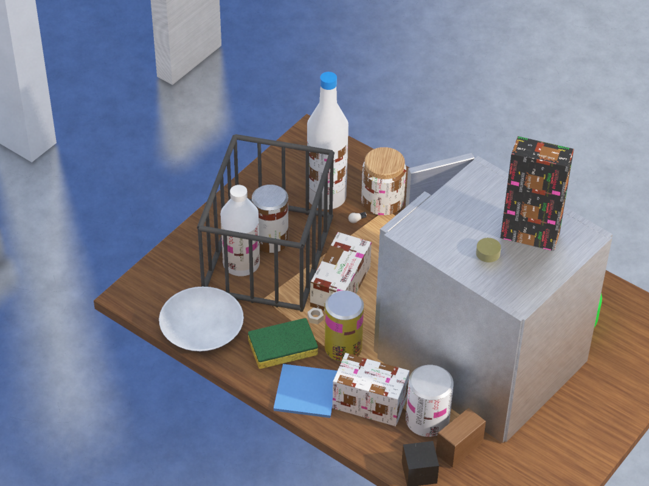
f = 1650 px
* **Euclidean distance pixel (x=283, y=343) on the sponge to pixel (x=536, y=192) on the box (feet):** 2
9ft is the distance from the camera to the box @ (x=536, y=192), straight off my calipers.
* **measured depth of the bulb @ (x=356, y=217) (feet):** 11
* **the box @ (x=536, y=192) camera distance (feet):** 9
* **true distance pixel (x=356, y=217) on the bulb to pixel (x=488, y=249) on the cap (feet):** 2
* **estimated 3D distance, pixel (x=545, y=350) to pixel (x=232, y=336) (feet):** 2
